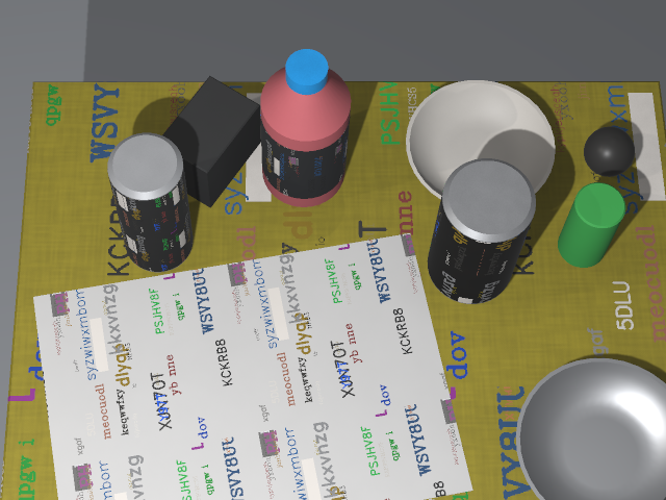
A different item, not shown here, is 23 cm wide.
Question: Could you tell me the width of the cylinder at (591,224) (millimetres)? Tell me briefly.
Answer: Looks like 37 millimetres.

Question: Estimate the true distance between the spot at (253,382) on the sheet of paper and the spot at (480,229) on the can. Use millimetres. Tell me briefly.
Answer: Around 212 millimetres, point to point.

